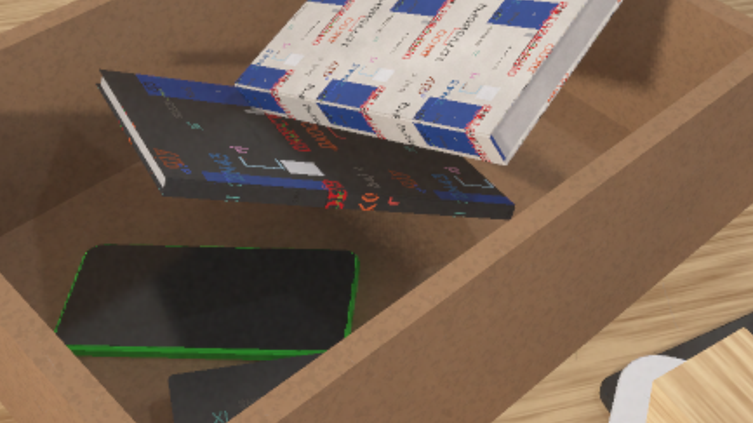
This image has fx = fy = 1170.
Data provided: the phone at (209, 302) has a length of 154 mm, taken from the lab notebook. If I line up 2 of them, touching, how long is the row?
308 mm
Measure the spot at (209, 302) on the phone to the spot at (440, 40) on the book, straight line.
191 mm
